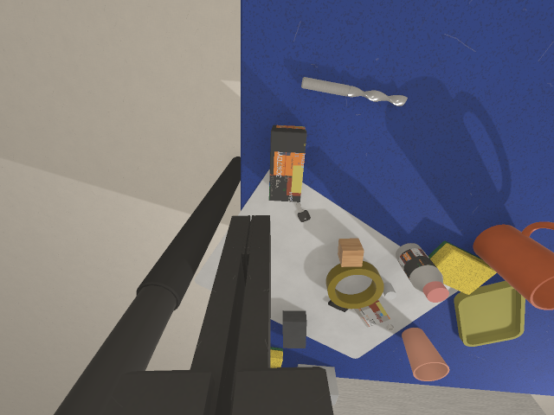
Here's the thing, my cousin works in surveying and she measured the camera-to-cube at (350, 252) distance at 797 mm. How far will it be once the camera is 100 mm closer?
697 mm
